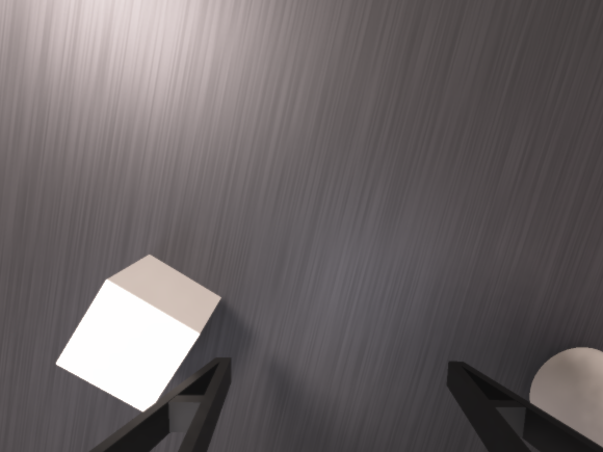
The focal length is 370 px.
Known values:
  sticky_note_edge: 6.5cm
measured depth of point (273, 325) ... 12.3cm
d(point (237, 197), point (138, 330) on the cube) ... 4.6cm
